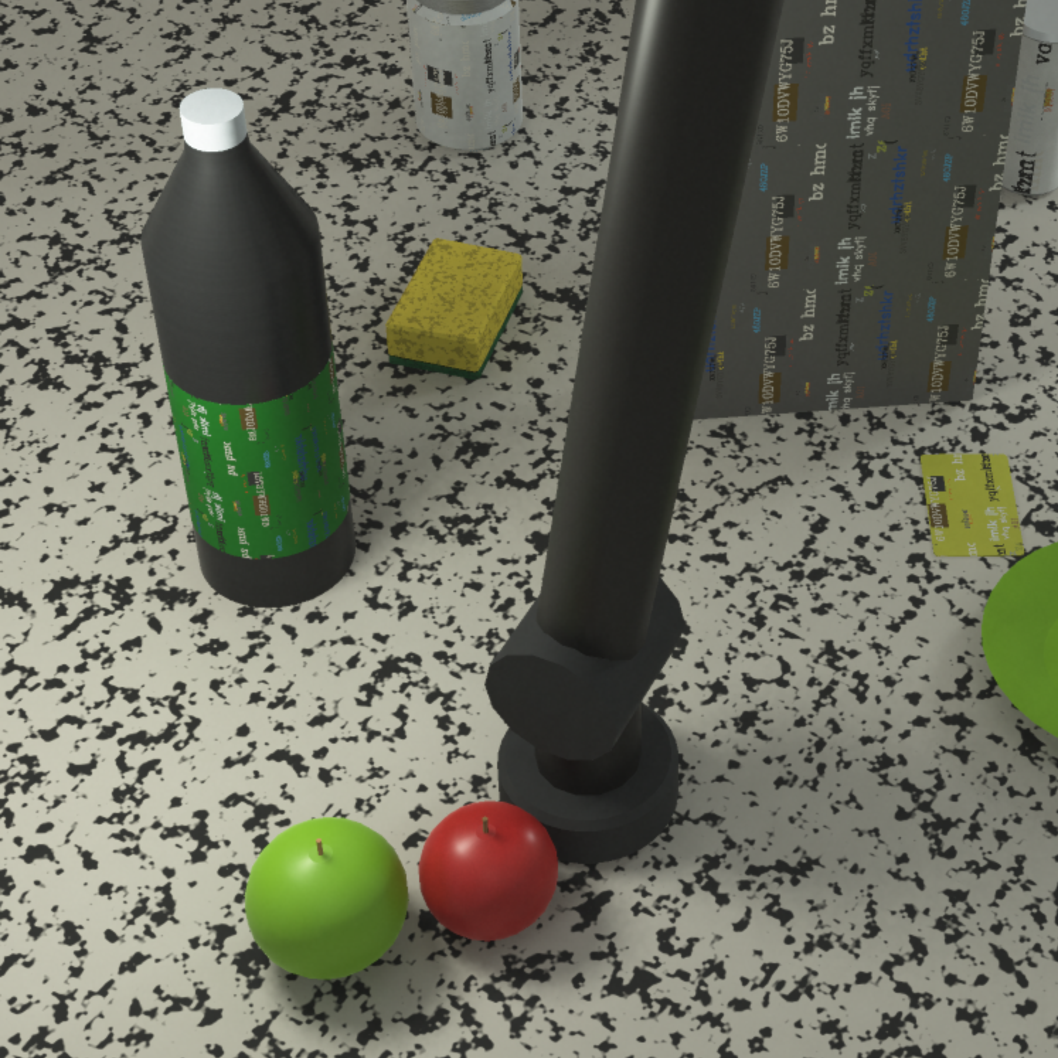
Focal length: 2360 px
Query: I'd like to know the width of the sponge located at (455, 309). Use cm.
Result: About 6.6 cm
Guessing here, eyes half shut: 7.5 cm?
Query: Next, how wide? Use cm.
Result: About 6.6 cm
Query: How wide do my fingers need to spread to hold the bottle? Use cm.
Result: About 8.5 cm
